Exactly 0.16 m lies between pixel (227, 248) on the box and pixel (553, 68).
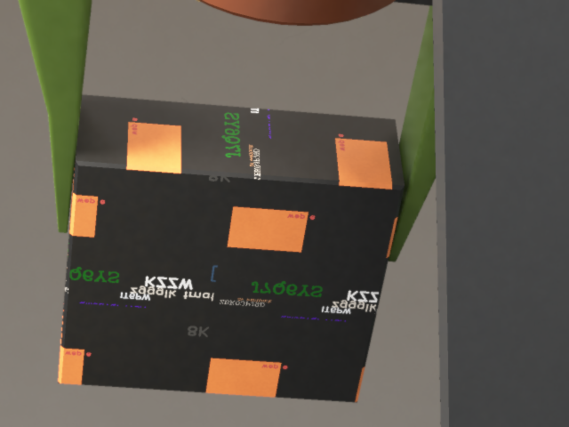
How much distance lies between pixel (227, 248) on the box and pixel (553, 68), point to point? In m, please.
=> 0.16 m
